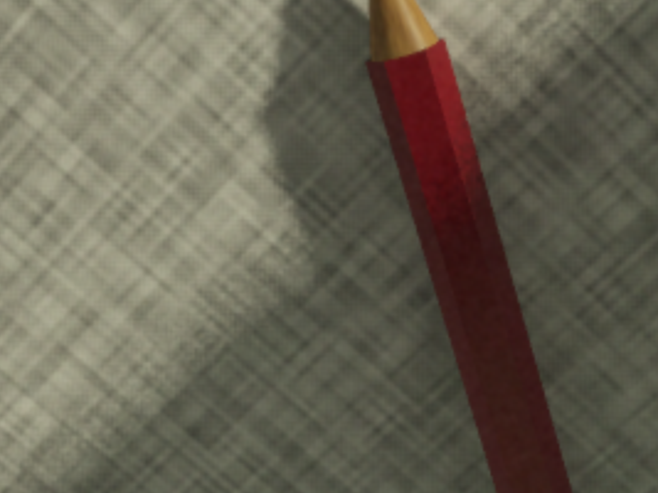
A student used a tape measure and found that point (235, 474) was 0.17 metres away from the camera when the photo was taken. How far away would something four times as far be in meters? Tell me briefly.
That would be 0.68 metres.
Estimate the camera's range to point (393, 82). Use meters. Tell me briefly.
It's 0.14 metres away.
